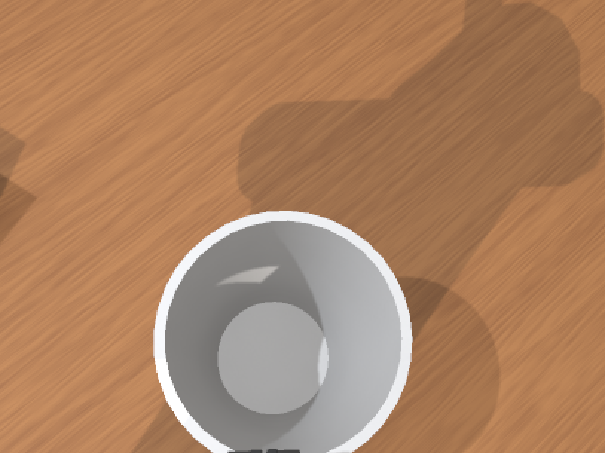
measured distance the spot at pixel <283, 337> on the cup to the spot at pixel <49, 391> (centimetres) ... 9.2
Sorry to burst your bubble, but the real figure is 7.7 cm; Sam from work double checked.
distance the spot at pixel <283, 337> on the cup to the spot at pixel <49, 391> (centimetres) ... 7.7
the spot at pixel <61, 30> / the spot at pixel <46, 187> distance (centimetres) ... 6.1
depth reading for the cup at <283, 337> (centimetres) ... 23.8
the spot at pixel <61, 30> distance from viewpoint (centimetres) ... 26.2
